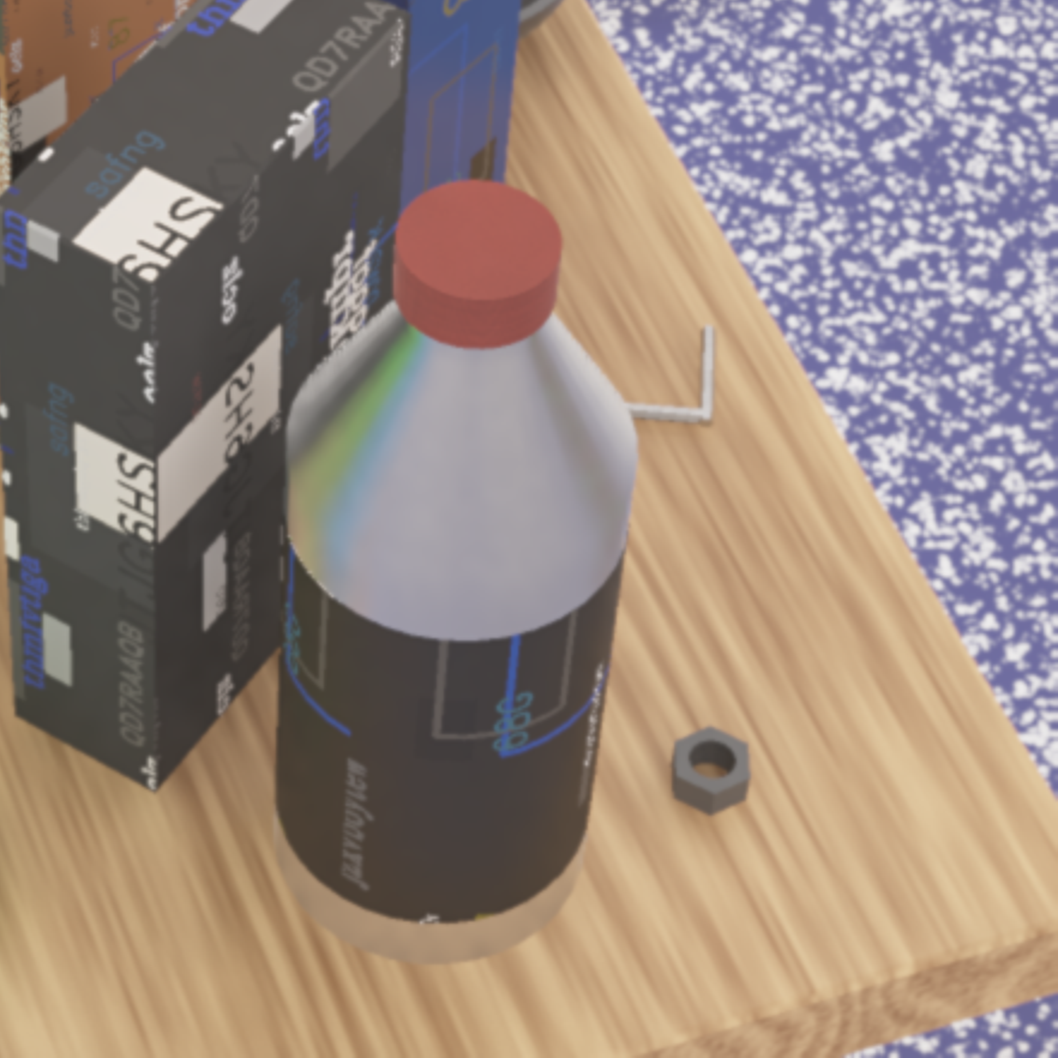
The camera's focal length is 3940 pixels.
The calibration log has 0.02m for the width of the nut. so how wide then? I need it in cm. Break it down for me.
Physical size = 2.0 cm (given)
No estimate is needed, so the answer is 2.0 cm.
